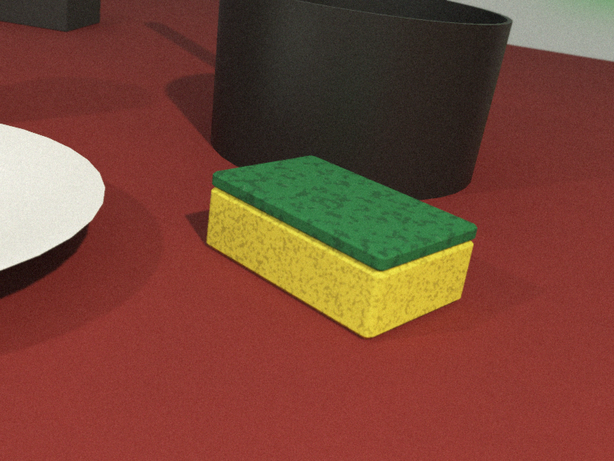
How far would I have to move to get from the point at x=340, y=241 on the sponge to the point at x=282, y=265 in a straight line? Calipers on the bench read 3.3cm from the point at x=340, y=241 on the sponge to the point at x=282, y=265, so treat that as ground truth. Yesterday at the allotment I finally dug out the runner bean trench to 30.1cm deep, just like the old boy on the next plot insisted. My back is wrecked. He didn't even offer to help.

3.3cm

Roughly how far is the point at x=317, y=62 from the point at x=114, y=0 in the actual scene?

Roughly 67.6cm

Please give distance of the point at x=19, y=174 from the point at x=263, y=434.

Roughly 18.3cm

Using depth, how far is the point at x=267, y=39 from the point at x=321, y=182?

Roughly 10.8cm

